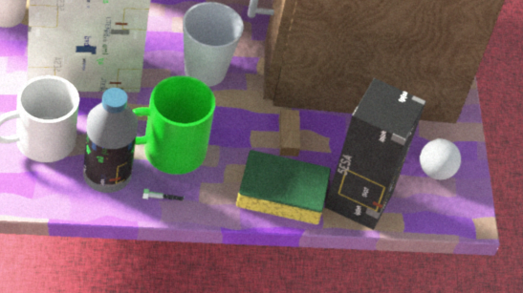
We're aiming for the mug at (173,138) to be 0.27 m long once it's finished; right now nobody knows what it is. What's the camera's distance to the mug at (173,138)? About 1.81 m from the camera.
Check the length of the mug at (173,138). That's around 0.13 m.
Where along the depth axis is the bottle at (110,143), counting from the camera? Its depth is about 1.75 m.
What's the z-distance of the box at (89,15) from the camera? It's about 1.81 m away.
